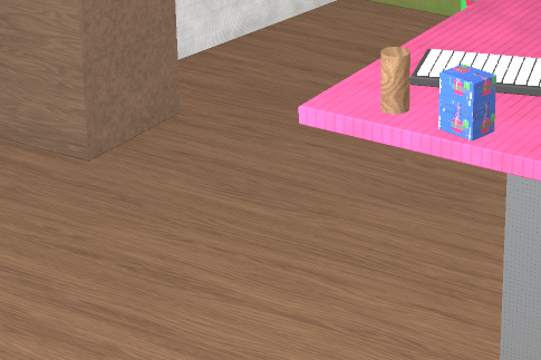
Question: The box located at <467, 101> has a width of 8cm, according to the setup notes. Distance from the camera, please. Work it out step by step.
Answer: True size = 8.0 cm (given)
Edges: (440, 101), (495, 103)
Size in the image = √((495 - 440)² + (103 - 101)²) = 55 px
Focal length ≈ 1580 px
Depth = focal length · true size / size in the image = 1580 · 8.0 / 55 = 229.8 cm
